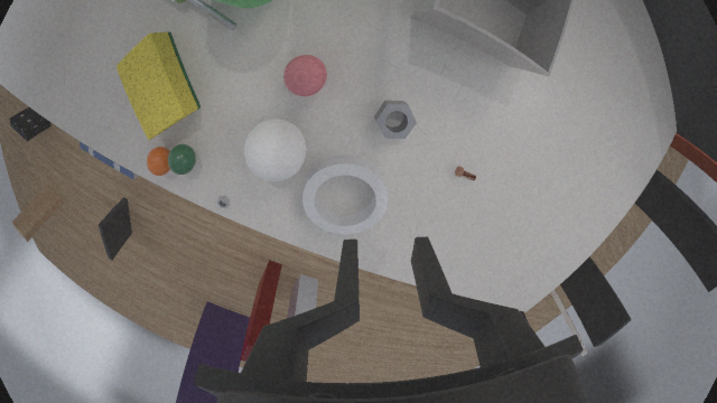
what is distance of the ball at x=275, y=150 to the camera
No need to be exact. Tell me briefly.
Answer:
The z-distance from the camera to the ball at x=275, y=150 is 22 cm.
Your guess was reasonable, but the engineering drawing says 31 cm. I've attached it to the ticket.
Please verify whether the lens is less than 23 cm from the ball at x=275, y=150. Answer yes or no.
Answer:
No.
